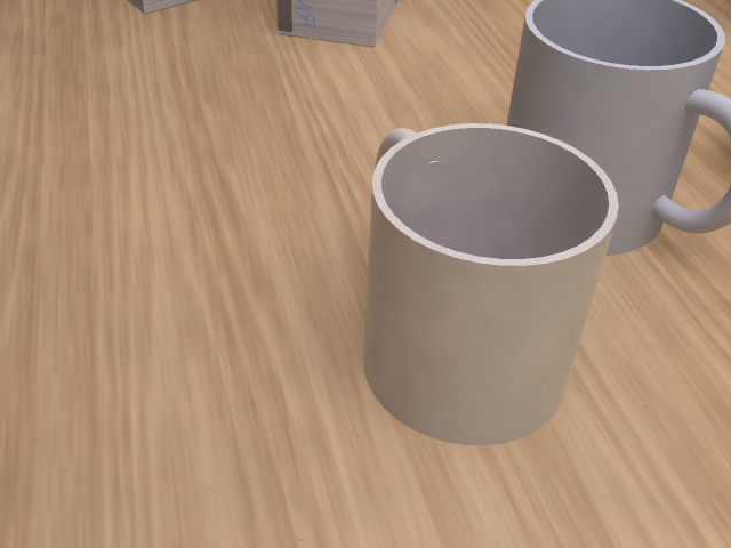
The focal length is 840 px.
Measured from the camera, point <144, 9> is 57.1 cm away.
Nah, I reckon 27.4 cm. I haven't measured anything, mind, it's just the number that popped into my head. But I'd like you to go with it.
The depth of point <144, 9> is 57.1 cm.
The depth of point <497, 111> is 48.9 cm.
